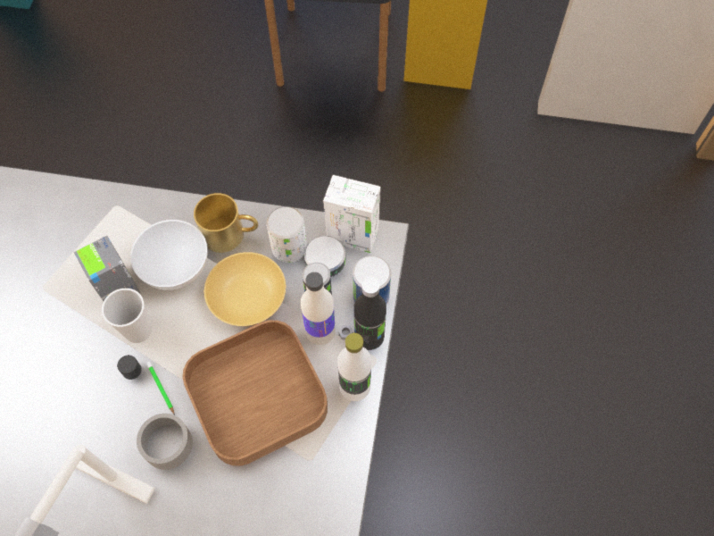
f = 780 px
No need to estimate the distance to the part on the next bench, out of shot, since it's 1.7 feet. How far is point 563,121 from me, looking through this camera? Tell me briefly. Approximately 9.3 feet.
